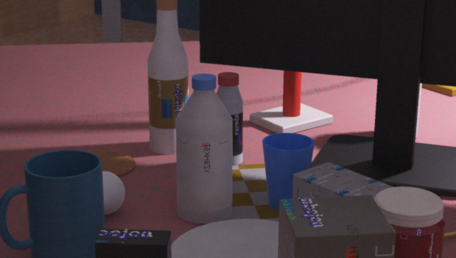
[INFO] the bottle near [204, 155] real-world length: 18.4 cm.
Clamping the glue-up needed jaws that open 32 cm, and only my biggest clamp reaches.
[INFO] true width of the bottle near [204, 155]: 6.7 cm.
